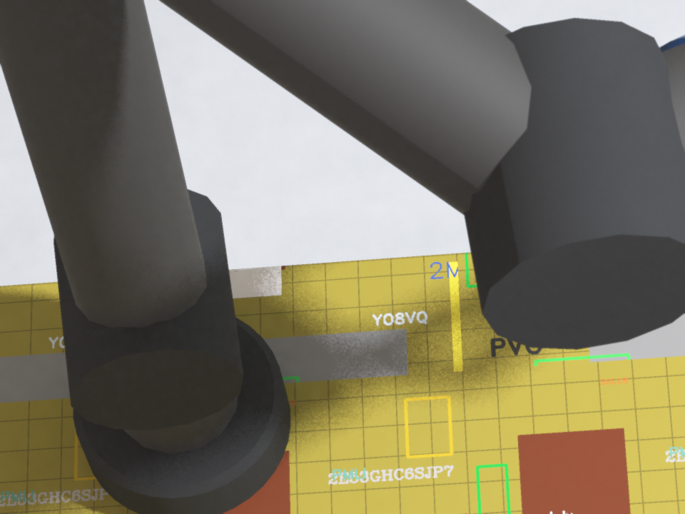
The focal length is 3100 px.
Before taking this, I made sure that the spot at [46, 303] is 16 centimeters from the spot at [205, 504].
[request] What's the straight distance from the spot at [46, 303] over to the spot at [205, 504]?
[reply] 16 centimeters
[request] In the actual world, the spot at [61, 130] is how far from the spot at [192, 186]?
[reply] 153.3 centimeters
